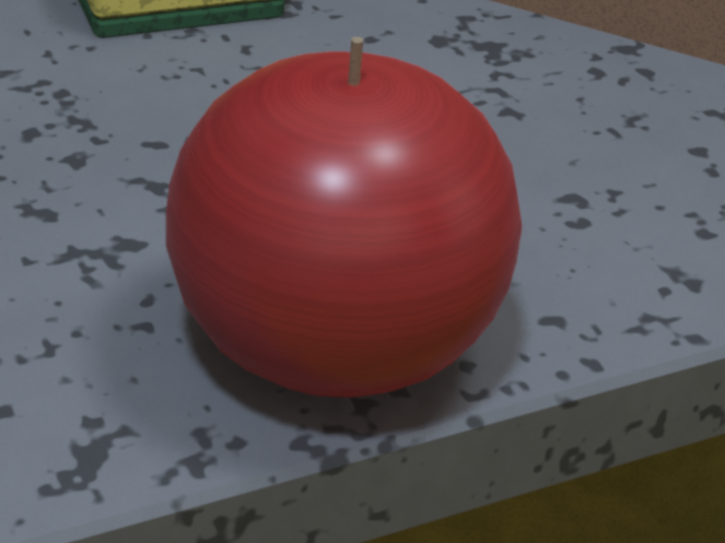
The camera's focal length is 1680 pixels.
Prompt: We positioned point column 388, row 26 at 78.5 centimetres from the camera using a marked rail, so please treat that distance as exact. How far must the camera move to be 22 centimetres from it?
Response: 56.5 centimetres.

